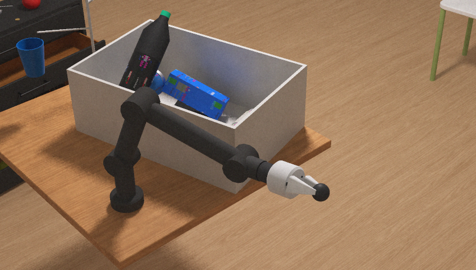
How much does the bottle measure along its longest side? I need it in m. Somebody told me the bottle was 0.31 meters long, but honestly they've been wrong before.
0.27 meters
